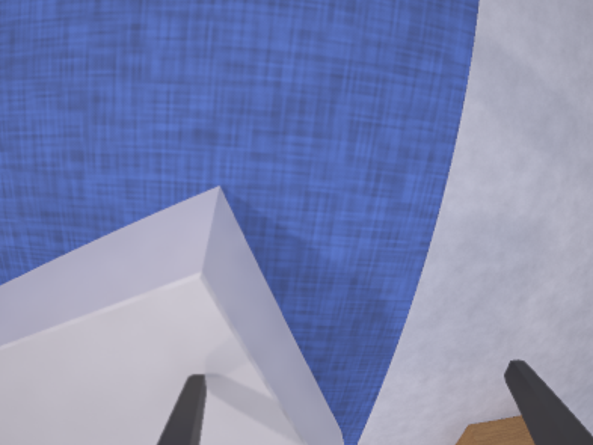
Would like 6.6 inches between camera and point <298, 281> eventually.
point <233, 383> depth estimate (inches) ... 3.7
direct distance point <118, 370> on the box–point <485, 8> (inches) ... 35.3
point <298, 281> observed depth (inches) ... 5.9
